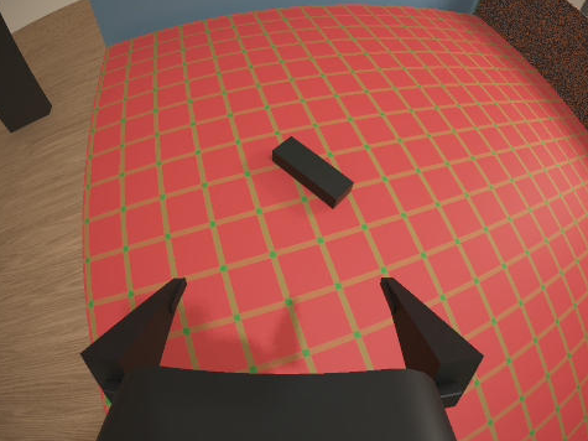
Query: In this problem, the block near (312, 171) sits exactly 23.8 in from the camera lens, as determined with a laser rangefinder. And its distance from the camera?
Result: 23.8 in.
